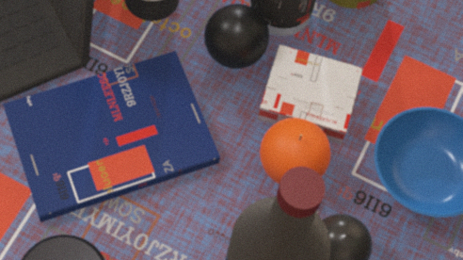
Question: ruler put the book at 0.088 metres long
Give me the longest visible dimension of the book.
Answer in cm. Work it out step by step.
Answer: Real span ≈ 8.8 cm, as given
Answer: 8.8 cm
